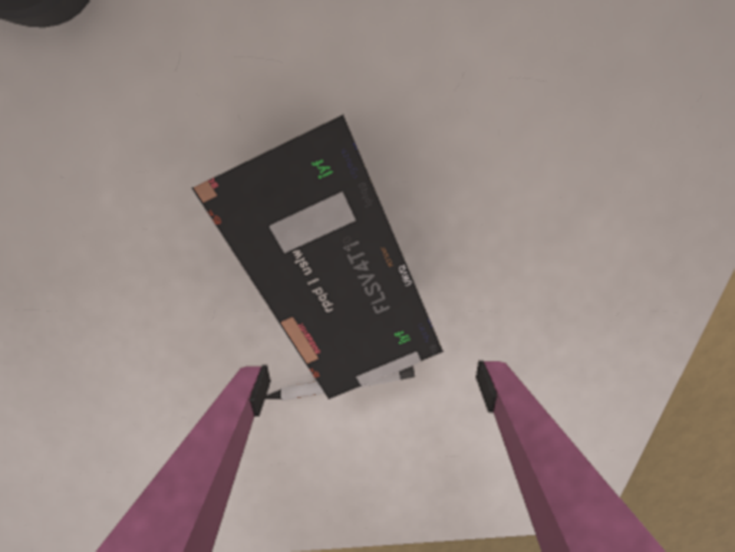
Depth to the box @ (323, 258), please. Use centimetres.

18.6

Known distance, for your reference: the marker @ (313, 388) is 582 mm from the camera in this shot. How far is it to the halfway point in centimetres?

29.1

